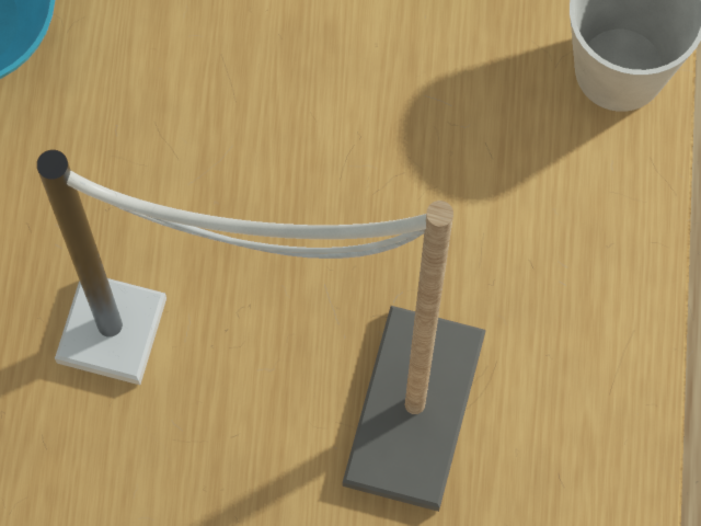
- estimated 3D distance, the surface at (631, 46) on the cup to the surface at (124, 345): 37 centimetres
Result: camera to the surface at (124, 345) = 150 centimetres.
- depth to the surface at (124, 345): 150 centimetres
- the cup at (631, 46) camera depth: 158 centimetres
